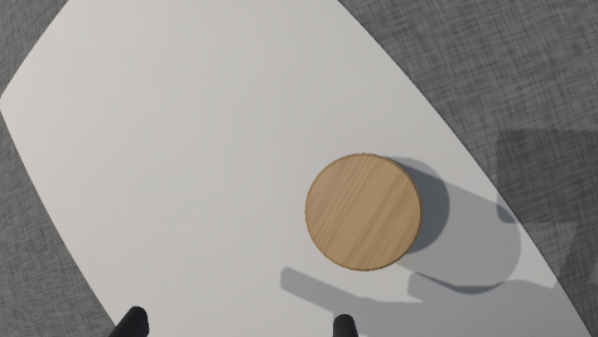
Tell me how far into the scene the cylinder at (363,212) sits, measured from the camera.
15.5 centimetres
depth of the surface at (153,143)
23.3 centimetres
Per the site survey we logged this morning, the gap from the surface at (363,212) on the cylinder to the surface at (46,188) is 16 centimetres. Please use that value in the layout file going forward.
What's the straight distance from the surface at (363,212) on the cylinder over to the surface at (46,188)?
16 centimetres
